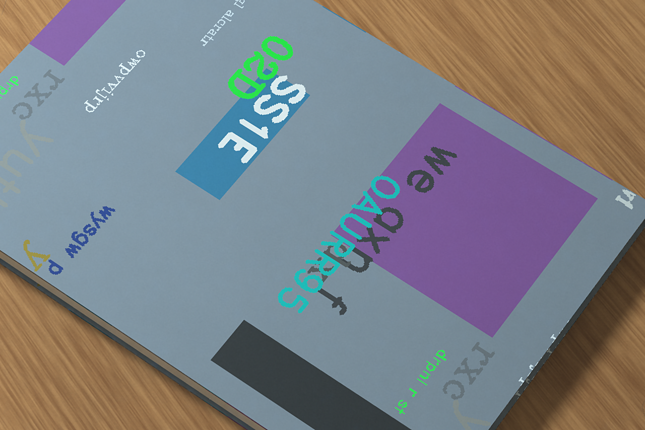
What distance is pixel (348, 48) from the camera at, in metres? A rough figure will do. 0.79 m.
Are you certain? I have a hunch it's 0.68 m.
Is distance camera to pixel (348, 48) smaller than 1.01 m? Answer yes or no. Yes.
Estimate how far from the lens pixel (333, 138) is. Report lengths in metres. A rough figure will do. 0.77 m.
